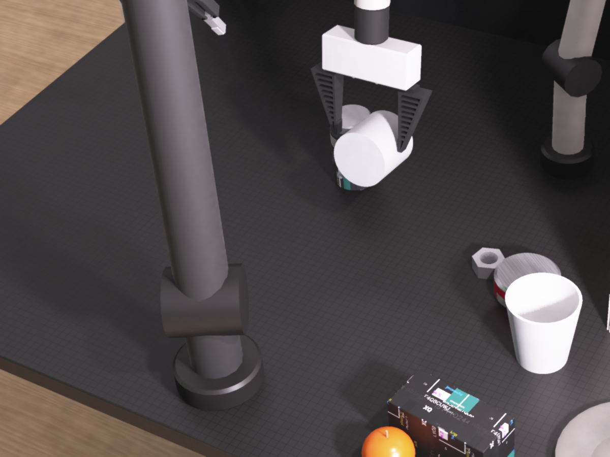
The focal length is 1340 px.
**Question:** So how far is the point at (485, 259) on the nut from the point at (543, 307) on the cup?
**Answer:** 0.16 m

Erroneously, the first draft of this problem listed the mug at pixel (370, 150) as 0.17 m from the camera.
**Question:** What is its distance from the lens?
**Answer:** 1.72 m

